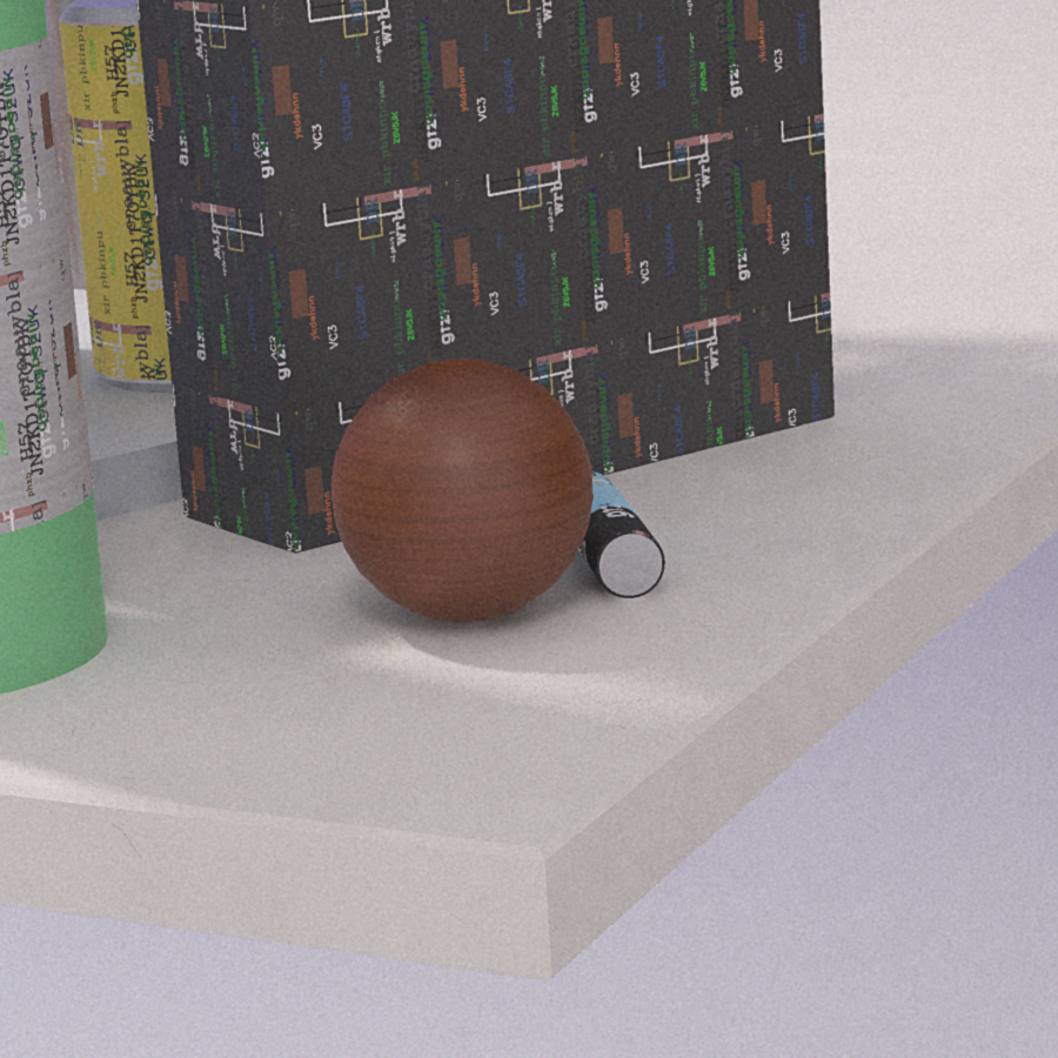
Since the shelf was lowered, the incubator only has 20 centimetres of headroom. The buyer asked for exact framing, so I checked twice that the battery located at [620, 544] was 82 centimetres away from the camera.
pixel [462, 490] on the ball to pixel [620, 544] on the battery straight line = 6 centimetres.
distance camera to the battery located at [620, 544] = 82 centimetres.
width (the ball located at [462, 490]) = 6 centimetres.
